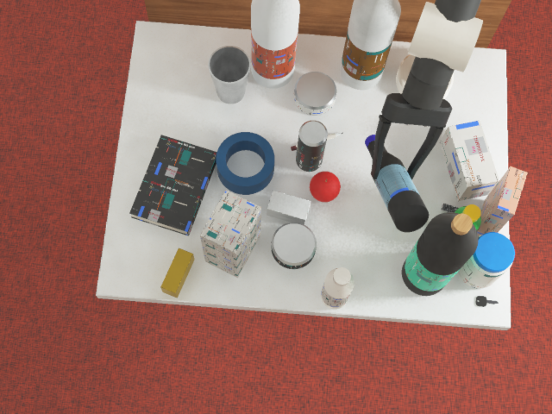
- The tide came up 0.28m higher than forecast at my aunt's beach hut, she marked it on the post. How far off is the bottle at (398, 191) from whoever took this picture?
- 1.43m.
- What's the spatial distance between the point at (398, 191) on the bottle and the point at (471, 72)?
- 0.45m.
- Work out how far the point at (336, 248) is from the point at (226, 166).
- 0.26m.
